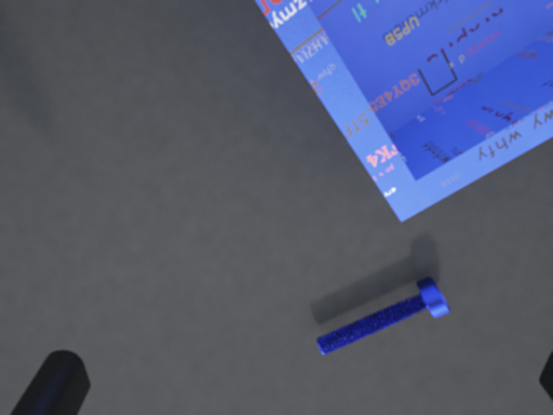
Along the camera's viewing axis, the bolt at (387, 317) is 115 millimeters out.
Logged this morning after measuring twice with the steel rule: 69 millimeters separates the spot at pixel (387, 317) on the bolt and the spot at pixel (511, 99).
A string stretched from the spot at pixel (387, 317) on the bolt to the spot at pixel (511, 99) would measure 69 millimeters.
